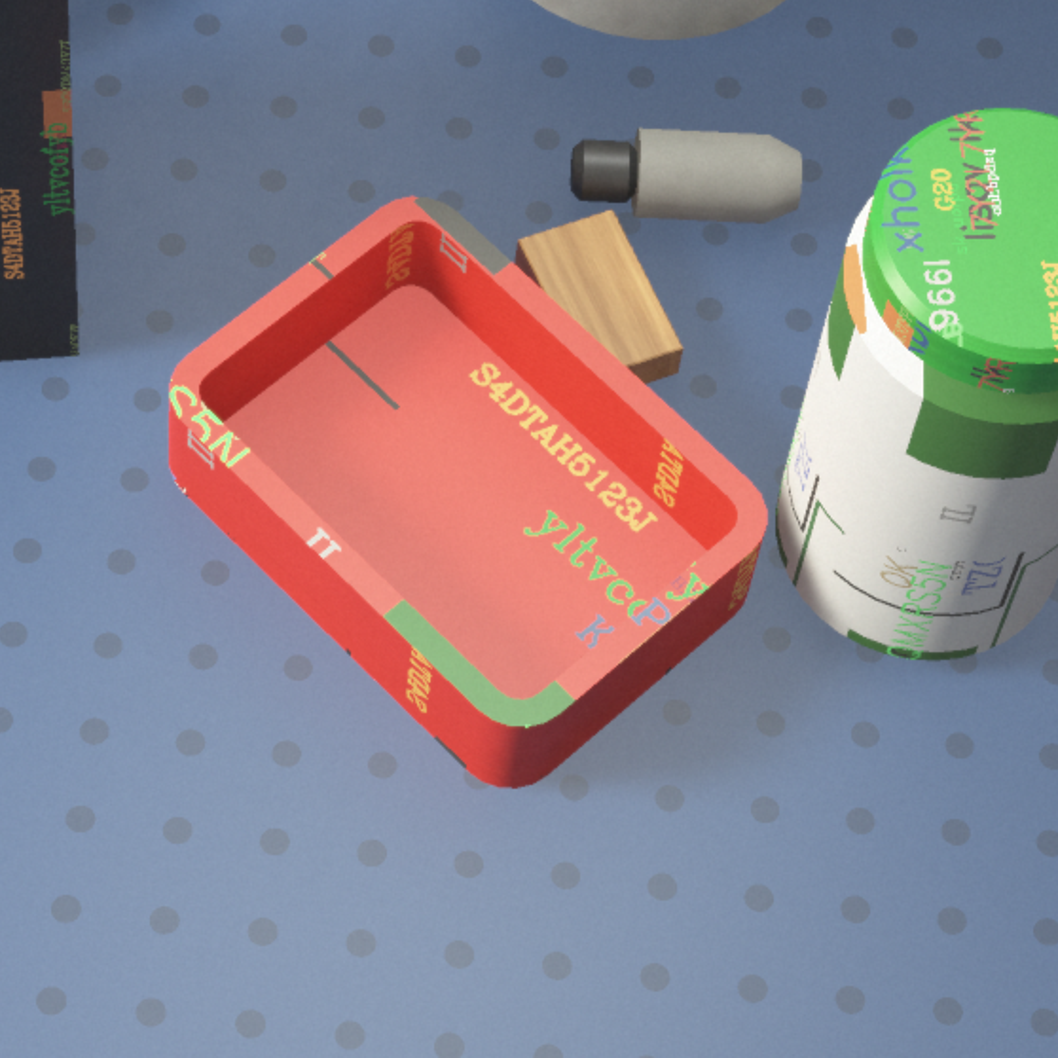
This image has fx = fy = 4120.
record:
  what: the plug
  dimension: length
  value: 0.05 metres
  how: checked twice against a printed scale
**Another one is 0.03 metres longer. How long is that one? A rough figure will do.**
0.08 metres

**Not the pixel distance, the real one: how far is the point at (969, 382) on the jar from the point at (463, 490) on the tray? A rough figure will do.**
0.14 metres

